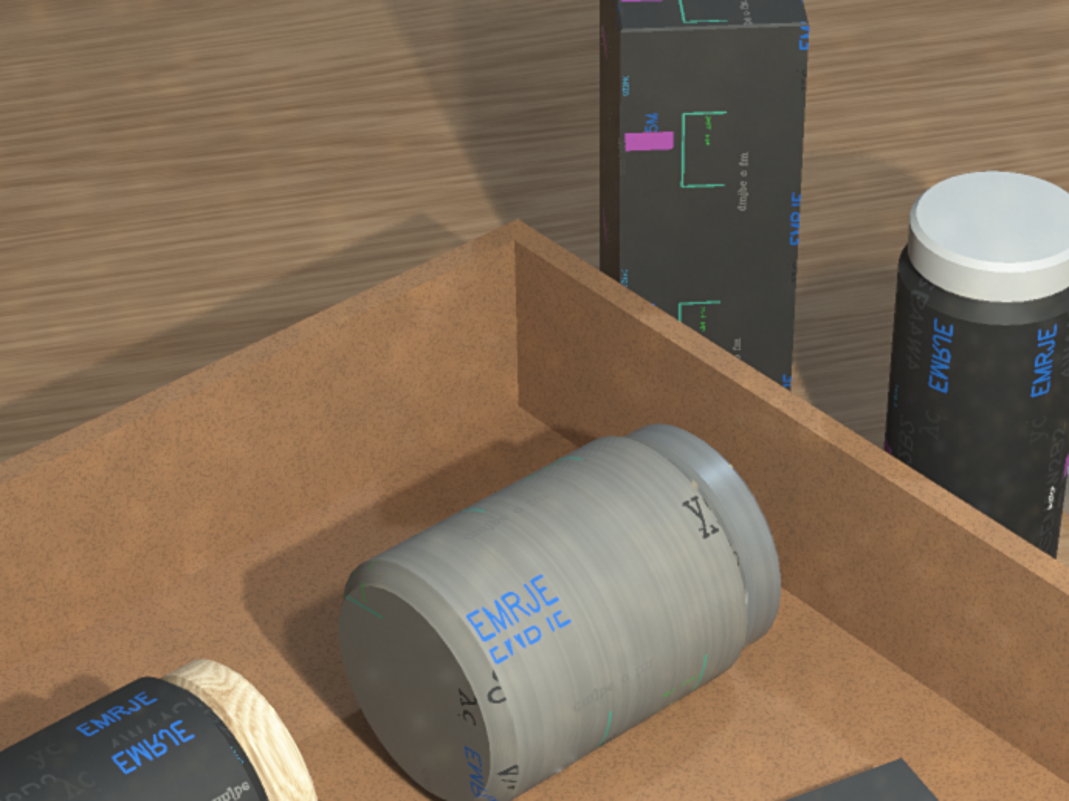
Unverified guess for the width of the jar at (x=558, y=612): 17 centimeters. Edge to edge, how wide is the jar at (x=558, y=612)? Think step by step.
Depth ≈ 91.6 cm
Edges: (492, 494), (631, 727)
Apparent size = sqrt((631 - 492)^2 + (727 - 494)^2) = 271 px
Focal length ≈ 2960 px
Real size = depth * apparent size / focal length = 91.6 * 271 / 2960 = 8.4 cm
